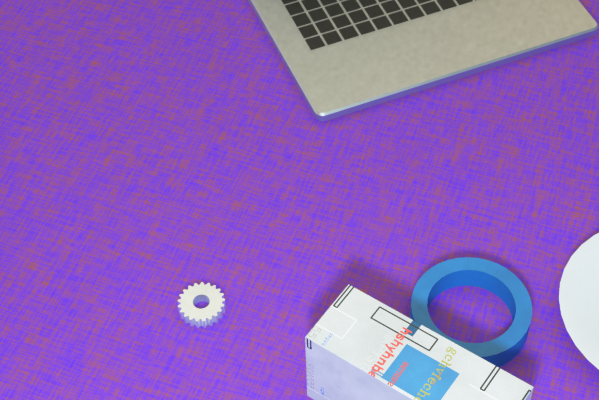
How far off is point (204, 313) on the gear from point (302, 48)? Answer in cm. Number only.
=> 33.8
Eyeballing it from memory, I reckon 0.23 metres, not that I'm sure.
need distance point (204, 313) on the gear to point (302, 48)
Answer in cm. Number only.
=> 33.8
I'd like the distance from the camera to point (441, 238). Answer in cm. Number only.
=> 115.3
